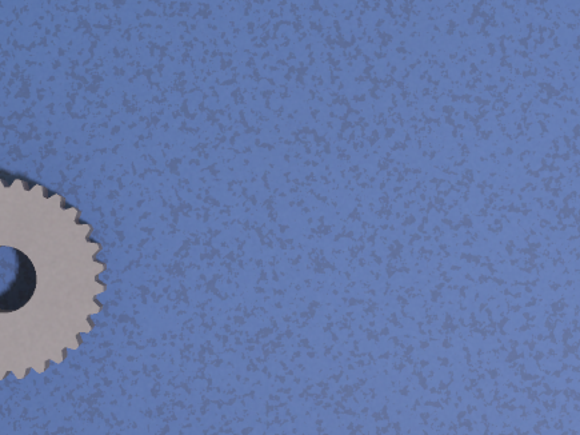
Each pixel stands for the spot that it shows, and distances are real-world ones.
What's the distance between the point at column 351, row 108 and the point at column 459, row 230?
Around 2.5 cm
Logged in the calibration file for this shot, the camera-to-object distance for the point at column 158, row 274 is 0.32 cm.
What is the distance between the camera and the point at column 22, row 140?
Around 40.6 cm
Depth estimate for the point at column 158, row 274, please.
That 0.32 cm doesn't fit this picture. I'd estimate 40.6 cm.
